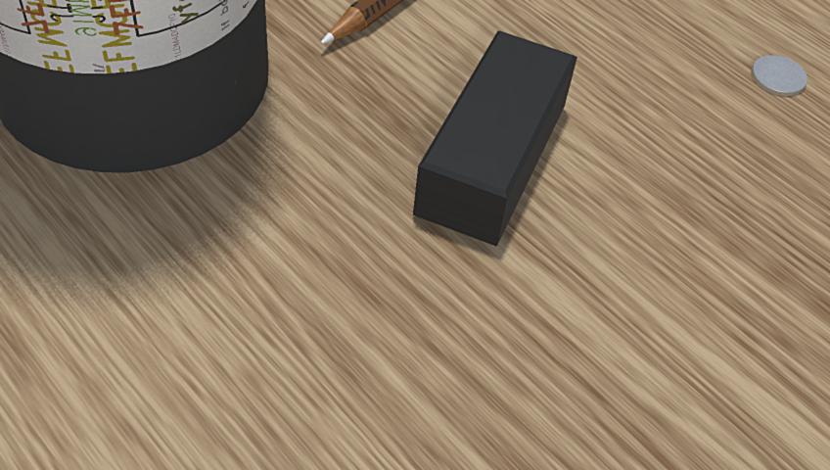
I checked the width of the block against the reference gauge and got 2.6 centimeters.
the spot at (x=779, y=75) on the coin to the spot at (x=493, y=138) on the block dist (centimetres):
10.3
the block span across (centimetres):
2.6
